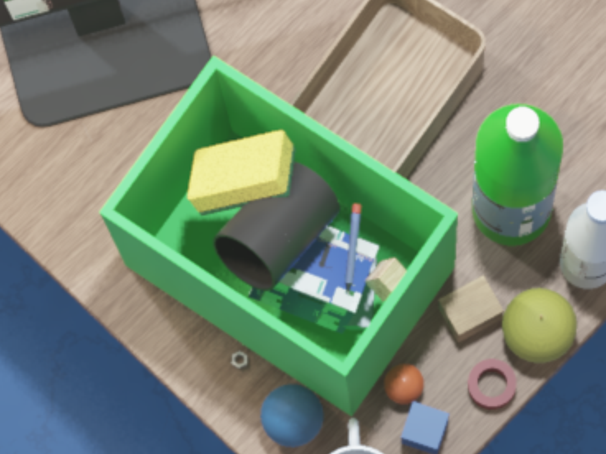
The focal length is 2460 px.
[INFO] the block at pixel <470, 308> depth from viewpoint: 2.62 metres
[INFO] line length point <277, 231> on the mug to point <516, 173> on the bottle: 0.25 metres
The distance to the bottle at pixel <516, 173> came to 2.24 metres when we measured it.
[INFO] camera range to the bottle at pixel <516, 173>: 2.24 metres
